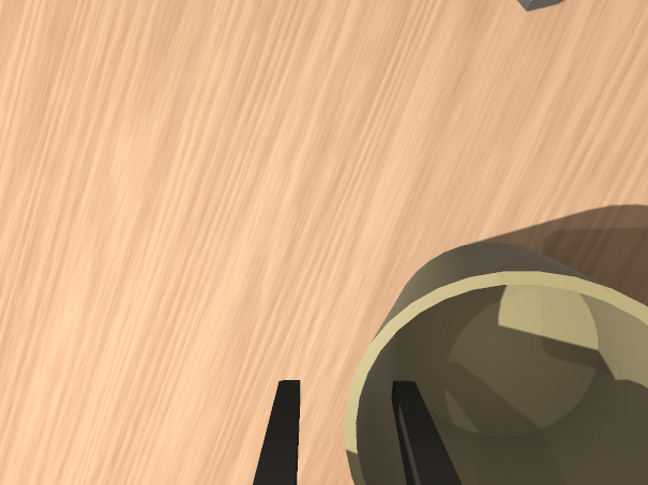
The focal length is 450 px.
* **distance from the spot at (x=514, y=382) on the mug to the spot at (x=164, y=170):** 7.5 inches
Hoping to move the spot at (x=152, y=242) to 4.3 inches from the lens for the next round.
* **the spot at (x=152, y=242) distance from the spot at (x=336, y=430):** 5.2 inches
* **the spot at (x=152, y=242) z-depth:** 9.2 inches
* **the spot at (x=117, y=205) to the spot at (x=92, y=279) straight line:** 1.8 inches
